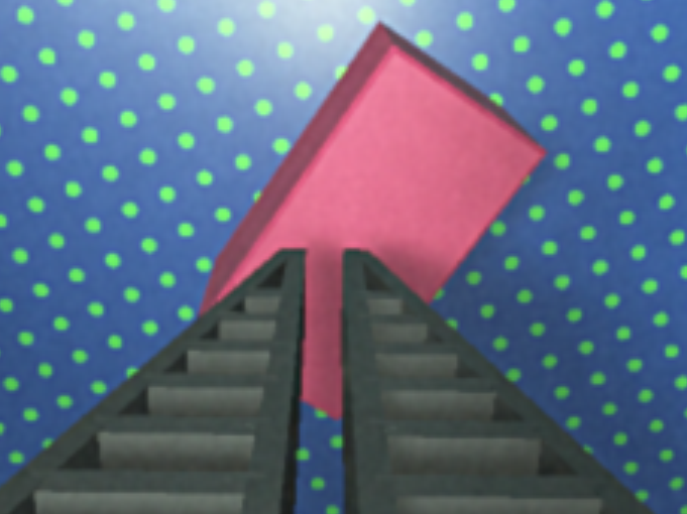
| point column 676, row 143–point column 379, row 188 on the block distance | 9.5cm |
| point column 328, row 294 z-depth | 18.7cm |
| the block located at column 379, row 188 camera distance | 17.8cm |
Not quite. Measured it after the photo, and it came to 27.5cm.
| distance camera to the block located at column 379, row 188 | 27.5cm |
